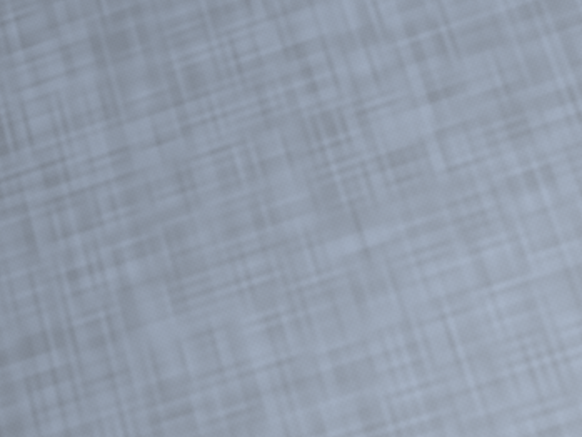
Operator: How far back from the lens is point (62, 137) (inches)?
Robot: about 10.9 inches
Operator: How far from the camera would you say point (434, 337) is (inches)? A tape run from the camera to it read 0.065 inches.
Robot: 0.065 inches can't be right. It looks like about 9.4 inches.
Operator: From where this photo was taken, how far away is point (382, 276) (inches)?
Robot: about 9.7 inches
